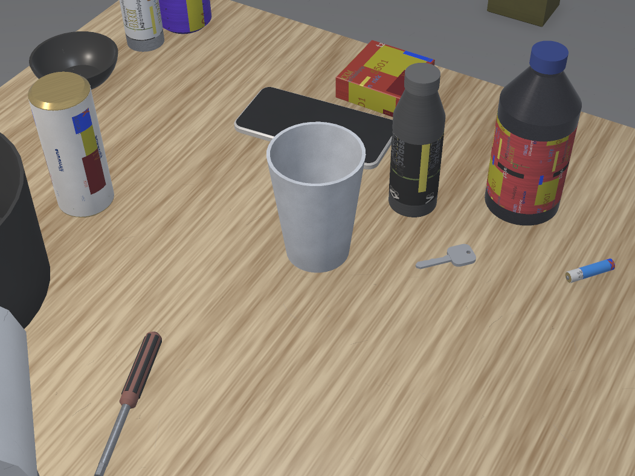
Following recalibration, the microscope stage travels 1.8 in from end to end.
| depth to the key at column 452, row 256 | 33.6 in. |
